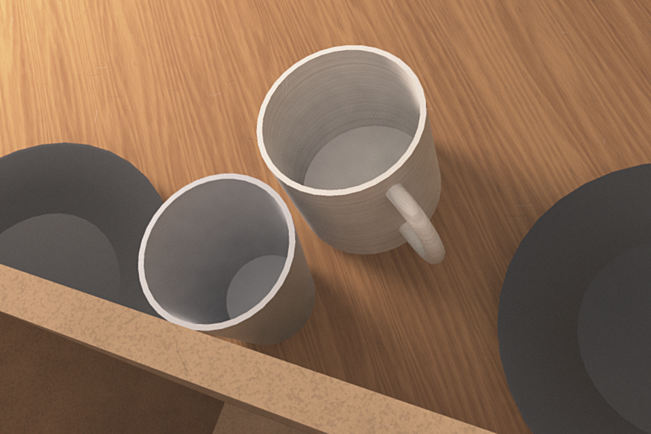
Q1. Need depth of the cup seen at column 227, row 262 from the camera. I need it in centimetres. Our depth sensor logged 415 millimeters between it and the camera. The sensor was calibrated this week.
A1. 41.5

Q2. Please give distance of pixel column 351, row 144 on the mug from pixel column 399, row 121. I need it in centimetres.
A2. 3.6

